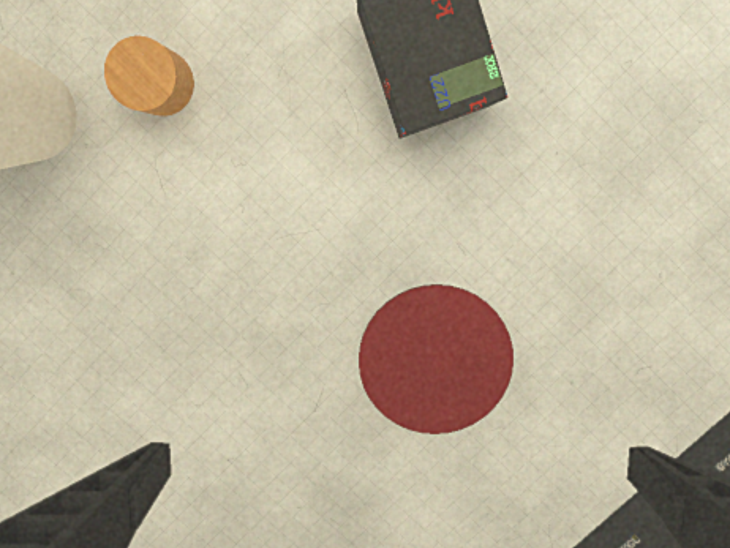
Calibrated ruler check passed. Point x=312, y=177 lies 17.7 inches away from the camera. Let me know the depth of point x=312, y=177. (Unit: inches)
17.7
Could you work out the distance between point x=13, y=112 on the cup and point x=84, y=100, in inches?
4.1
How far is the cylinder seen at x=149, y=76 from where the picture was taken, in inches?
15.5
